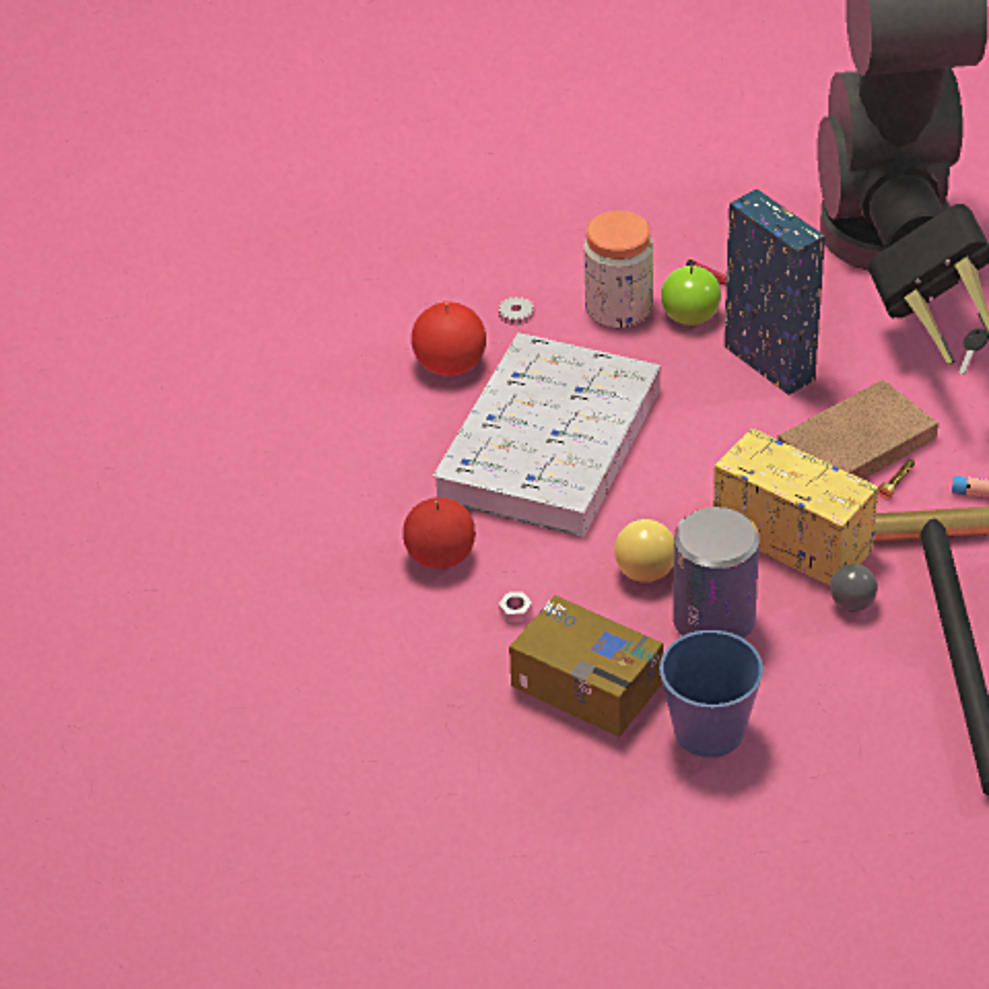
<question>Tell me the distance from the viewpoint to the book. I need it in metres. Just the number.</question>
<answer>2.29</answer>
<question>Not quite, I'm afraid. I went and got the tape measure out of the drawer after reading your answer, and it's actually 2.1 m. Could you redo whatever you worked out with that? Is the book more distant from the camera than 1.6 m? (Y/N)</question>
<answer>Y.</answer>
